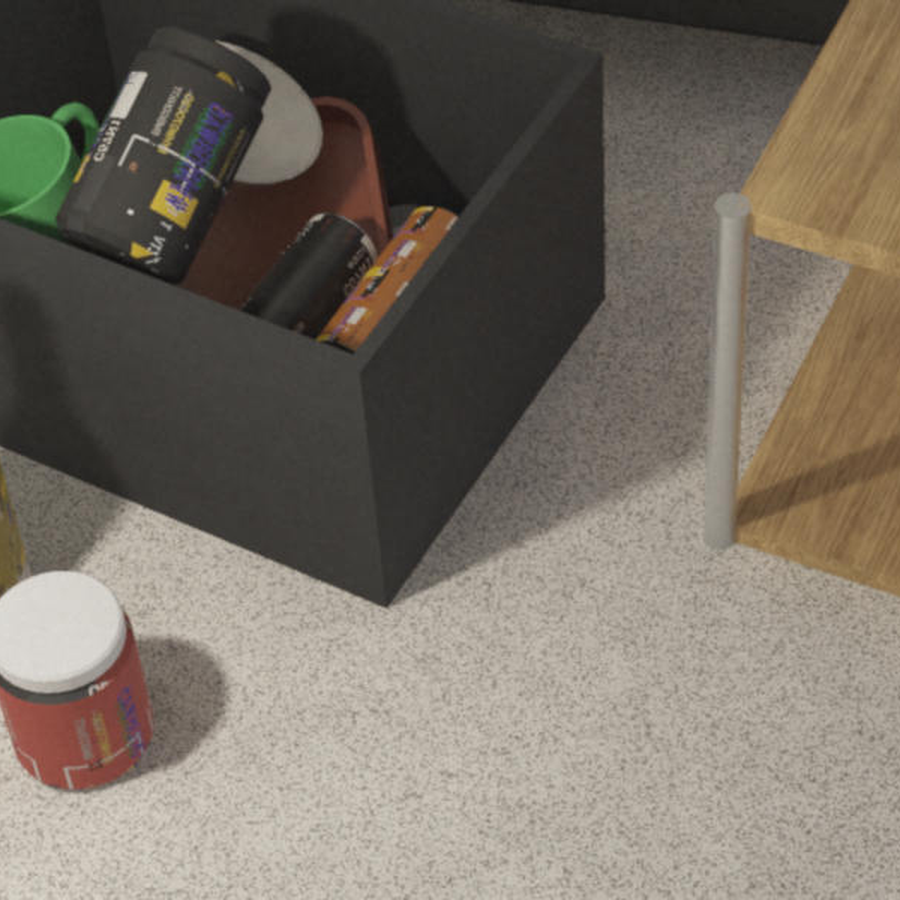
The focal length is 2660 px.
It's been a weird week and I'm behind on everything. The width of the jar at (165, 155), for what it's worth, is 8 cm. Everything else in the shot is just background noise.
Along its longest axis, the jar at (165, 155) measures 14 cm.
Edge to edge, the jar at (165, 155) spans 8 cm.
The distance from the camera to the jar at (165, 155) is 151 cm.
